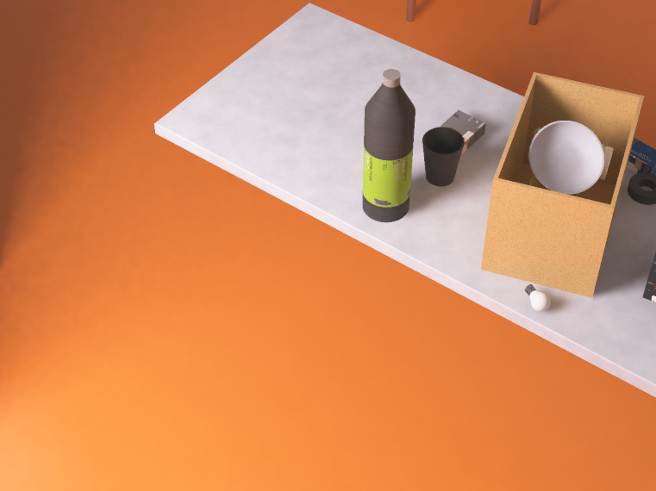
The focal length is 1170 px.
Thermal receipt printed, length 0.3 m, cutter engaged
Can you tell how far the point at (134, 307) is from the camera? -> Approximately 2.83 m
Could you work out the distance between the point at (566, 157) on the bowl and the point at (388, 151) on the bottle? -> Approximately 0.31 m
